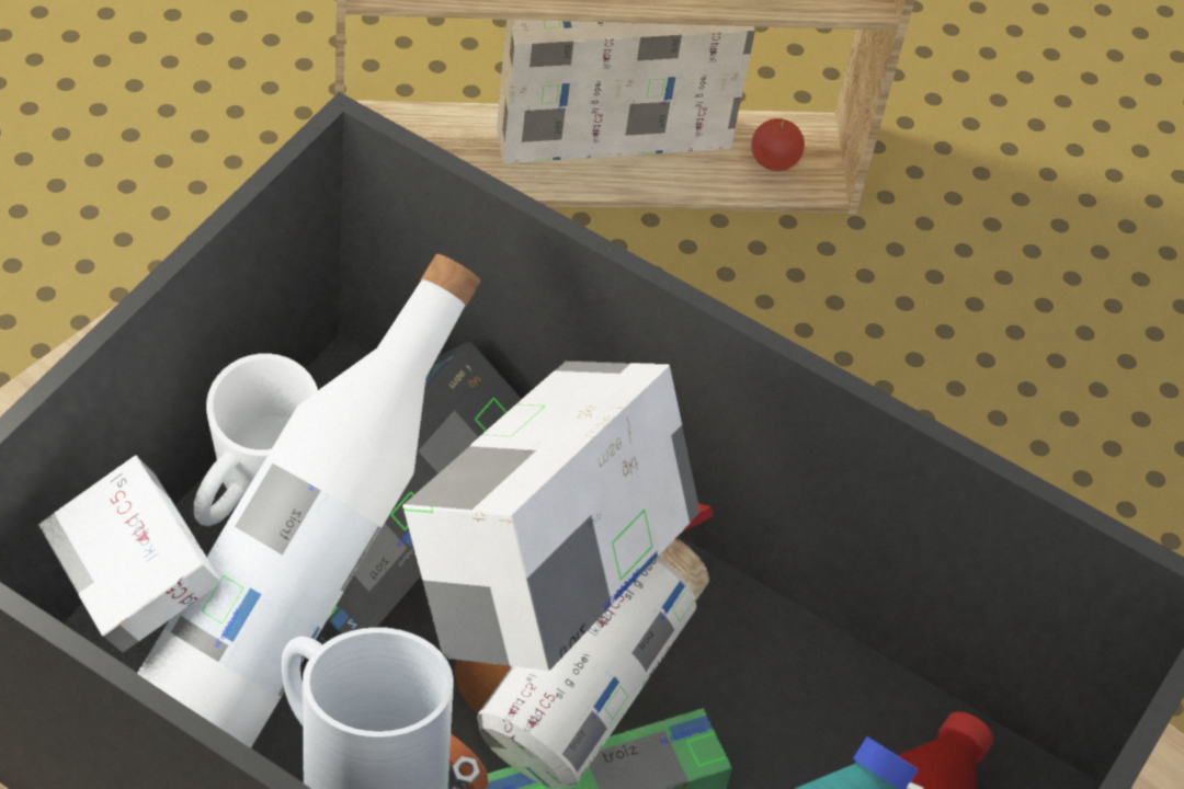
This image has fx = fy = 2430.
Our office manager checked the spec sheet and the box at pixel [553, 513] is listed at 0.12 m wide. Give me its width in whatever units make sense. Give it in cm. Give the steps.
Physical size = 12.0 cm (your figure)
Answer: 12.0 cm
